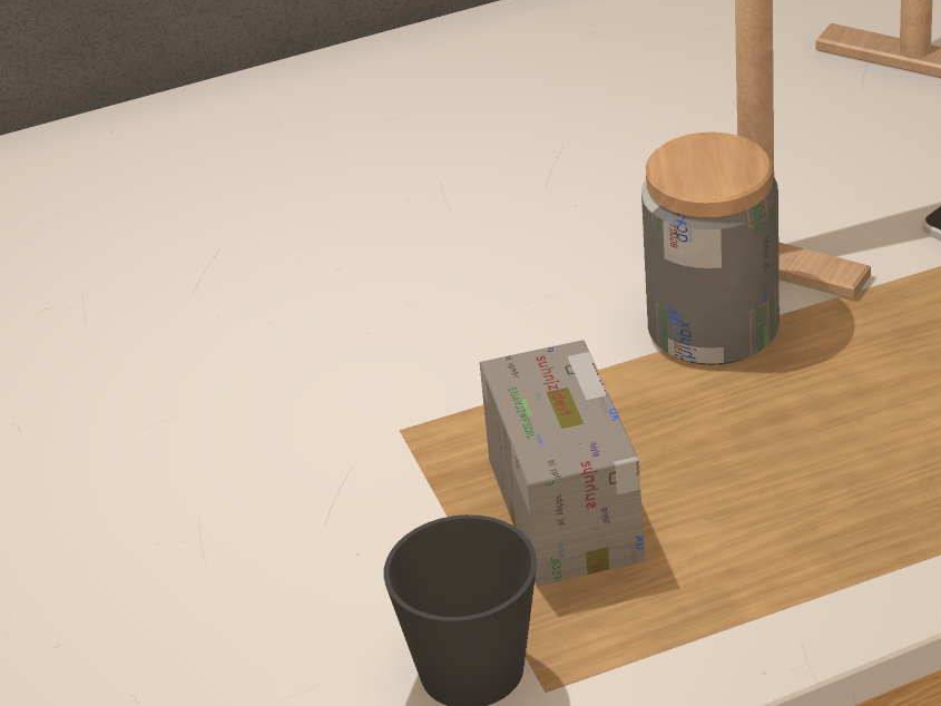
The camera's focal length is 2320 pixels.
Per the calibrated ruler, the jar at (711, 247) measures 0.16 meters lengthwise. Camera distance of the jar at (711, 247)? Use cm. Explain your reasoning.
Actual span = 16.0 cm (your figure)
Edges: (709, 132), (712, 364)
Apparent span = sqrt((712 - 709)**2 + (364 - 132)**2) = 232 px
Depth = focal length * actual span / apparent span = 2320 * 16.0 / 232 = 160.0 cm
